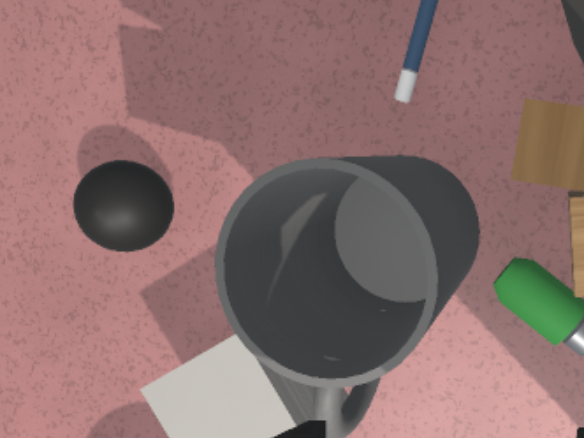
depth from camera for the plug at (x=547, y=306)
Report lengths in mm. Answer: 256 millimeters
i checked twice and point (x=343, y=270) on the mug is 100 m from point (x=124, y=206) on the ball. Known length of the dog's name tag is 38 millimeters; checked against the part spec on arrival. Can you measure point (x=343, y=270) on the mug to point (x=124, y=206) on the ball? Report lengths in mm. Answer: That 100 m doesn't fit this picture. I'd estimate 100 millimeters.
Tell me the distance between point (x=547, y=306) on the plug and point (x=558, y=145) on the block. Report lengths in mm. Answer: 67 millimeters
